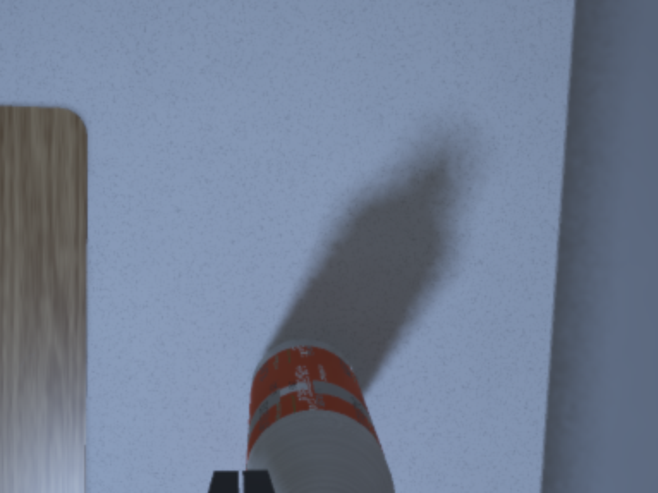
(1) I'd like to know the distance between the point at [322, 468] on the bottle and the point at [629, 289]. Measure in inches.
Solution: Approx. 35.9 inches.
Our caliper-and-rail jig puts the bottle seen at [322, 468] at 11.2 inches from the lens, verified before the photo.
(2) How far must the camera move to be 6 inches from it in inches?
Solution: 5.2 inches.
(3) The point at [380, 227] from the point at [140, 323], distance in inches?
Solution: Approx. 5.6 inches.
